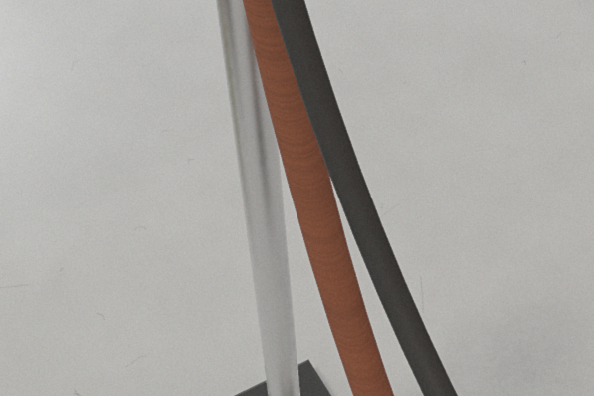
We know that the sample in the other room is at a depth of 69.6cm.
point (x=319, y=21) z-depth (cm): 73.3
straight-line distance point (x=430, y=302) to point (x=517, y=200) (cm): 7.7
